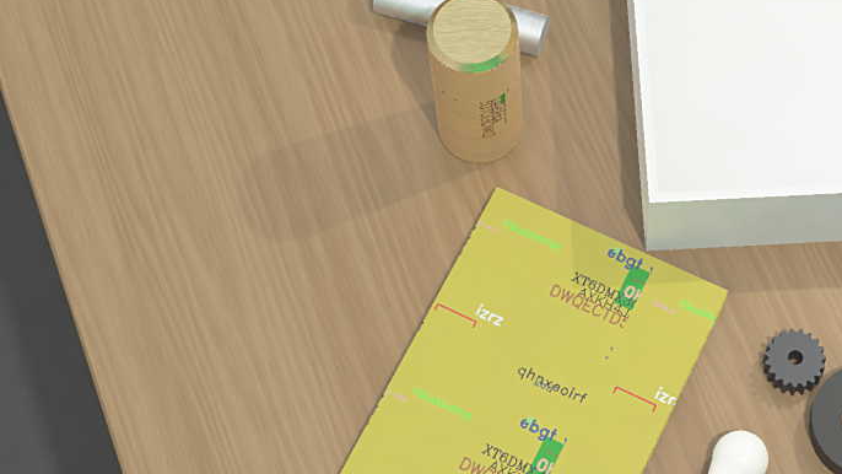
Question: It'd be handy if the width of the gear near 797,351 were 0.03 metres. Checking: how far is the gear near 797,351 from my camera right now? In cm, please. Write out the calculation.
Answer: Physical size ~ 3.6 cm
Endpoints: (763, 356), (824, 366)
Size in the image = sqrt((824 - 763)**2 + (366 - 356)**2) = 62 px
Focal length ~ 2200 px
Depth = focal length * physical size / size in the image = 2200 * 3.6 / 62 = 127.7 cm
